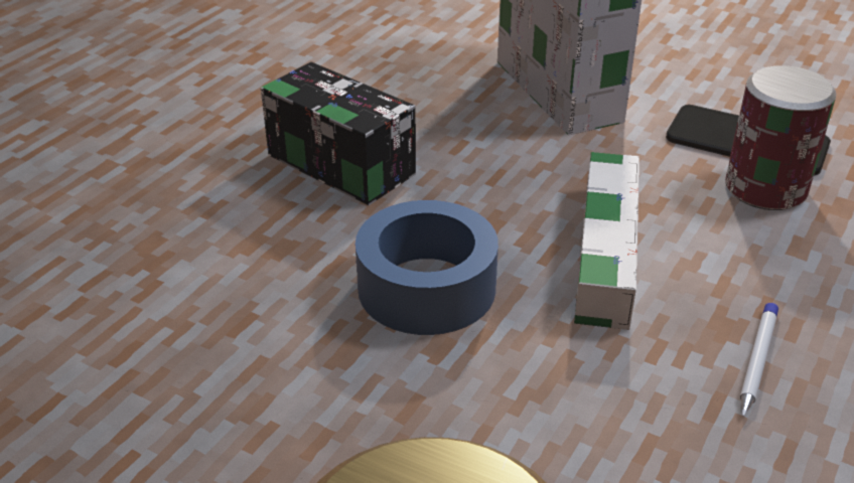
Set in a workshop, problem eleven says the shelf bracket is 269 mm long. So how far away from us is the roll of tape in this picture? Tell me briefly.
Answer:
That's 741 mm.
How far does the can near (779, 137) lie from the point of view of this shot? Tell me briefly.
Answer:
The depth is 847 mm.
